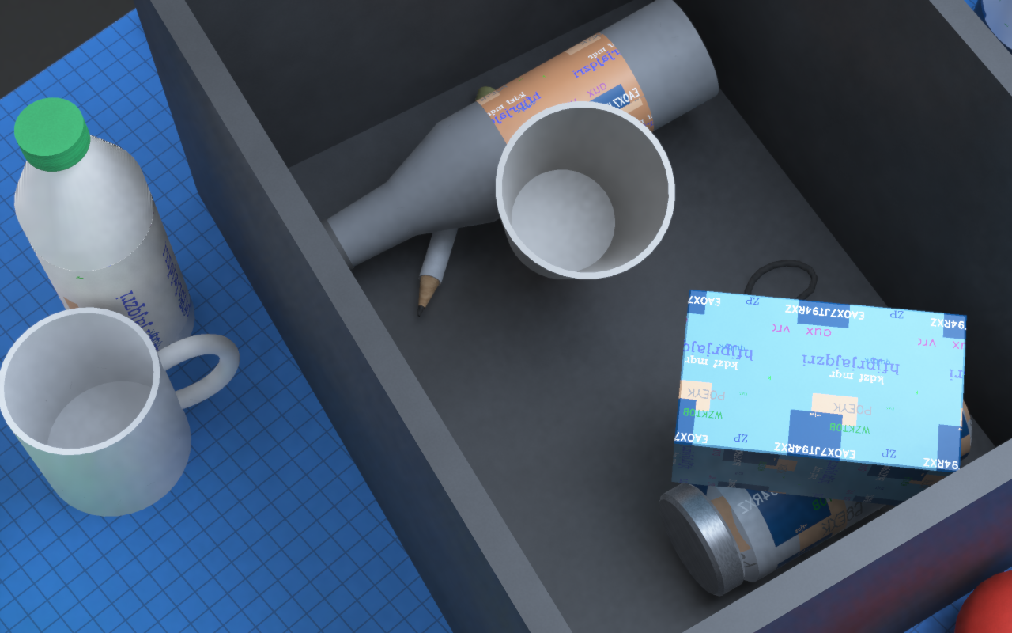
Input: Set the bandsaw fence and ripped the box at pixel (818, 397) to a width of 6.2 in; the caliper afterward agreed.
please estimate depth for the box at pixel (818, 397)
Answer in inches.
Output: 37 in.
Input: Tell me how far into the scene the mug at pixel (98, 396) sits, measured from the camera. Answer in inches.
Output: 44.7 in.
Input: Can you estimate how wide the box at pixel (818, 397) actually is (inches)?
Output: 6.2 in.
